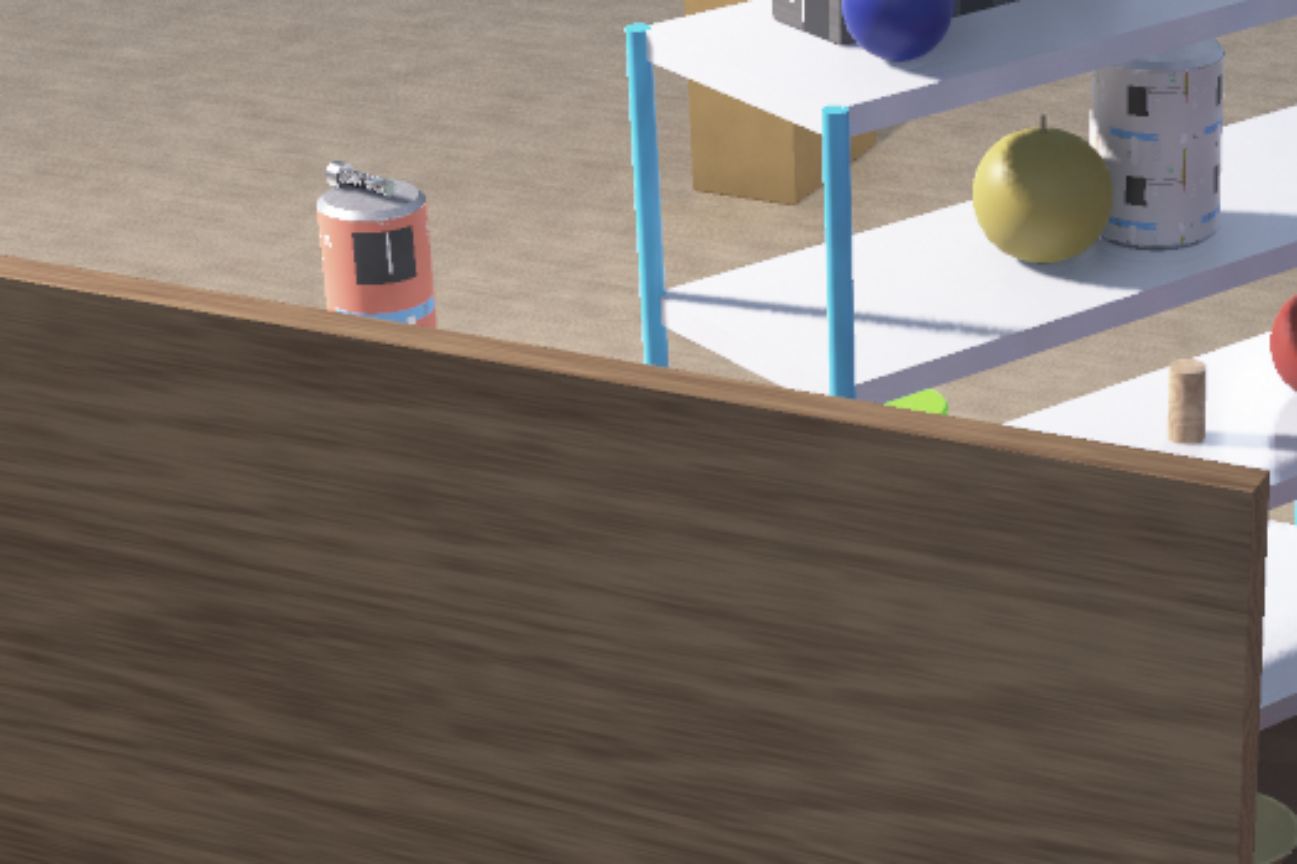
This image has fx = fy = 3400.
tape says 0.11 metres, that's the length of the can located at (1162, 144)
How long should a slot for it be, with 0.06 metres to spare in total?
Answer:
Going by the figure you gave, it's 0.17 metres.
